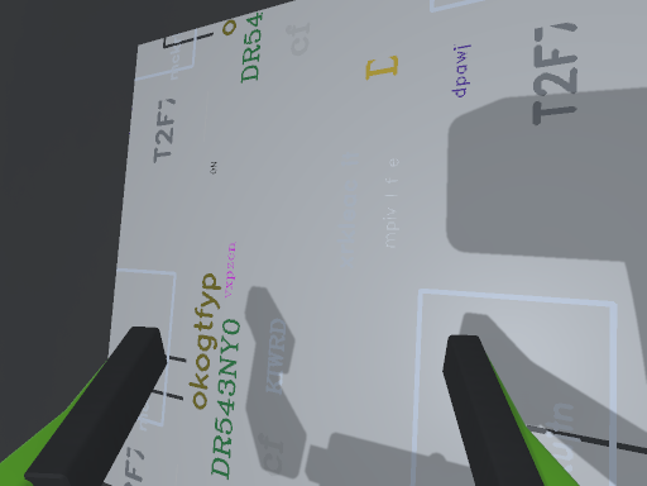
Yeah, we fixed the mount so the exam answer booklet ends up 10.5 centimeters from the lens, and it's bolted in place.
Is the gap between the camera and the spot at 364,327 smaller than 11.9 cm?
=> No
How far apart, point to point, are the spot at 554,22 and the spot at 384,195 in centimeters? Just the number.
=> 7.1
